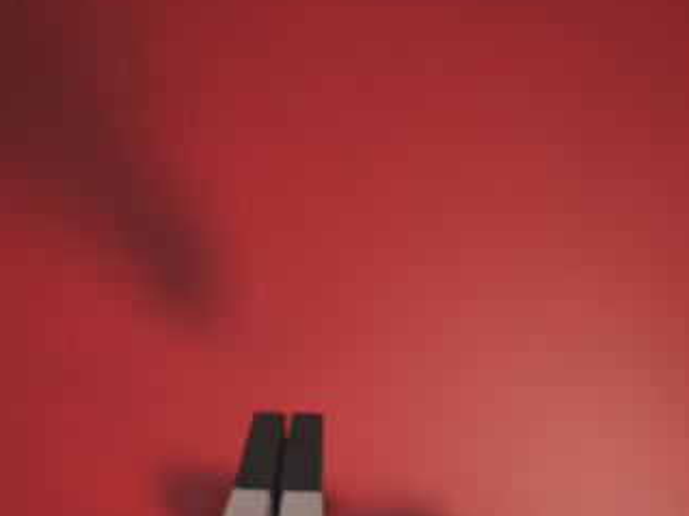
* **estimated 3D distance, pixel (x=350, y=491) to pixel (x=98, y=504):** 10 cm
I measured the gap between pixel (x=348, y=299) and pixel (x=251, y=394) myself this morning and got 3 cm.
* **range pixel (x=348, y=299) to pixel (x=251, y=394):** 3 cm
